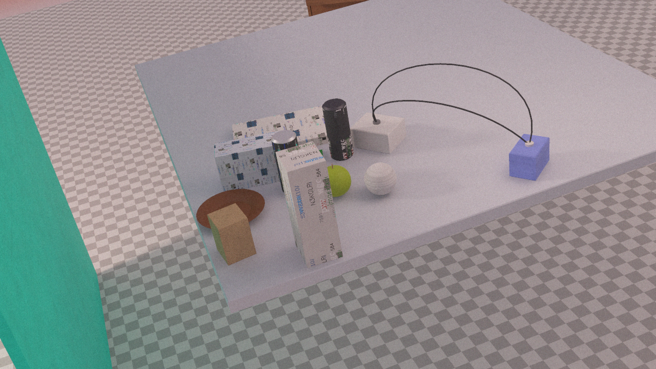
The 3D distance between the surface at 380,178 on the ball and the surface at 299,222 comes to 0.25 metres.
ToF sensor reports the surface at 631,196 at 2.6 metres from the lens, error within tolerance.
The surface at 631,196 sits 2.6 metres from the camera.
